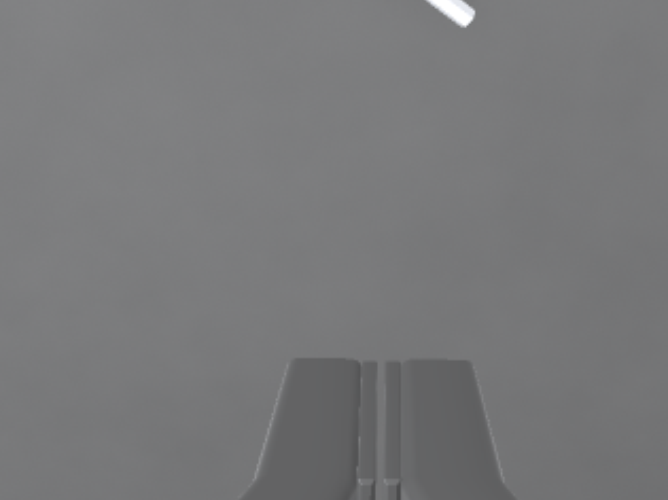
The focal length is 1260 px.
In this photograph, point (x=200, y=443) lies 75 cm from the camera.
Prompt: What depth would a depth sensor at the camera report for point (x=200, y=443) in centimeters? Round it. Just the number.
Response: 75

